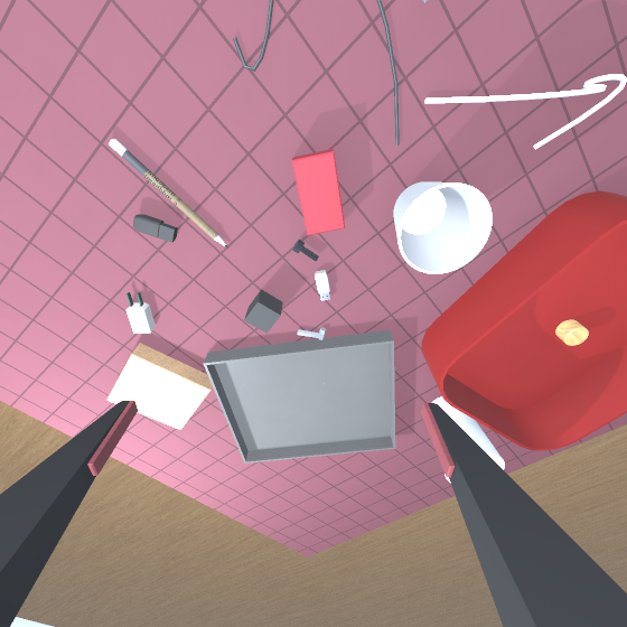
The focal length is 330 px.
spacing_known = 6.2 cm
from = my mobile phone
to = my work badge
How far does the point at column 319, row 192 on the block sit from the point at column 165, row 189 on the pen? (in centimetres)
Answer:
16.3 cm
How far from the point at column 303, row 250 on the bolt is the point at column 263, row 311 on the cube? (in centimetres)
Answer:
8.8 cm
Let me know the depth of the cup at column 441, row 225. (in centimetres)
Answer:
36.8 cm
